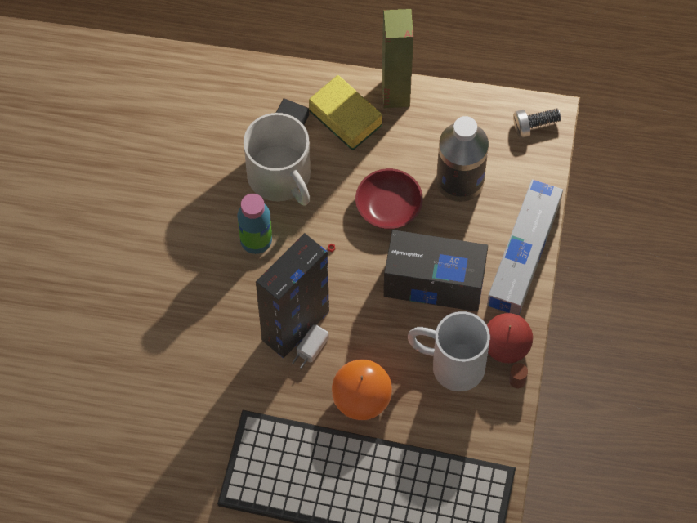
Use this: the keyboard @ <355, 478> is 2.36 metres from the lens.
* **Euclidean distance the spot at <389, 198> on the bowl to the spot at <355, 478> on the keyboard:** 0.37 metres.
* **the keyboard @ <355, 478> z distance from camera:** 2.36 metres.
